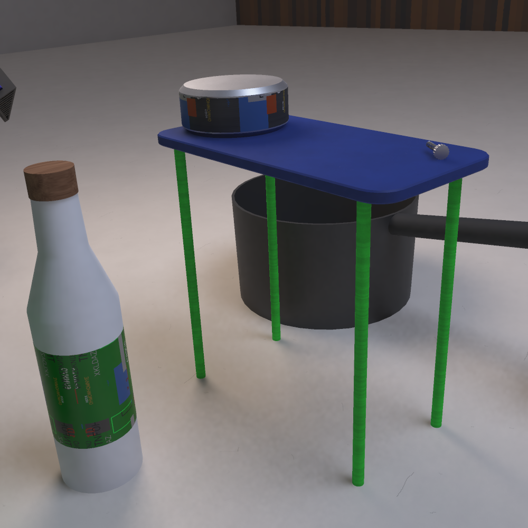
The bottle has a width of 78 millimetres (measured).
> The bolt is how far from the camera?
551 millimetres from the camera.
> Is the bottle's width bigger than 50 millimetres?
Yes.
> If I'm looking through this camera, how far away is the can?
Depth: 643 millimetres.
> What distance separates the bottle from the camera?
It's 565 millimetres away.
